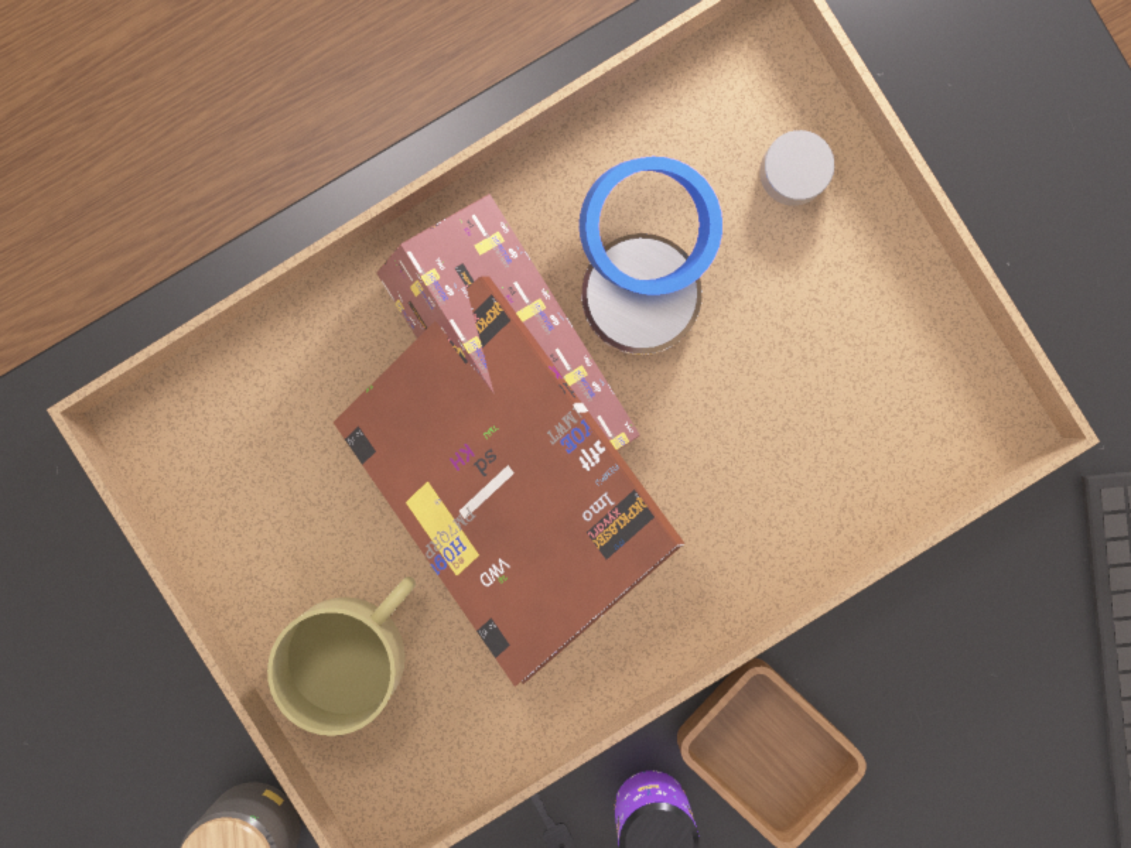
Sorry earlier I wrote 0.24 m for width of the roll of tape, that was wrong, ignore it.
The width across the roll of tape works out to 0.1 m.
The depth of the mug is 1.51 m.
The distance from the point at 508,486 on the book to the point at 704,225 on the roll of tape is 0.23 m.
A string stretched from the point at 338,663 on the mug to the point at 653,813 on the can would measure 0.27 m.
